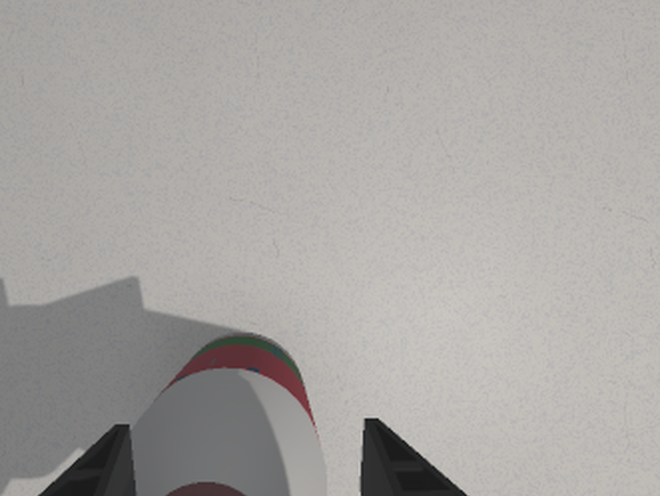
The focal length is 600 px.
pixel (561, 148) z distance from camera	311 mm
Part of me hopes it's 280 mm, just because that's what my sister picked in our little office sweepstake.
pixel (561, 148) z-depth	311 mm
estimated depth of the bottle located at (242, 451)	148 mm
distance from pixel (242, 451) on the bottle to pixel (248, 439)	5 mm
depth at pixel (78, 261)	286 mm
